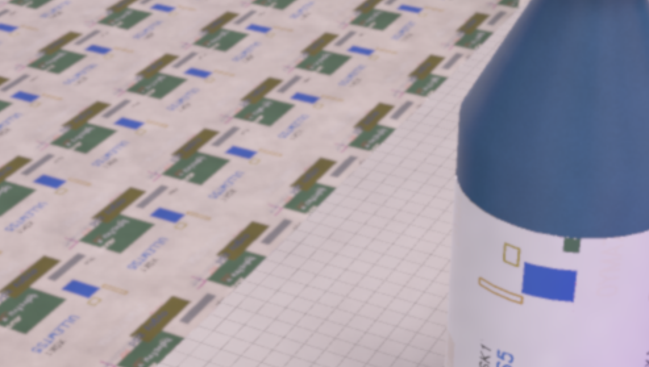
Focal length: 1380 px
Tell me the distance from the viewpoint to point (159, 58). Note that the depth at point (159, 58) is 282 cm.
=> 282 cm
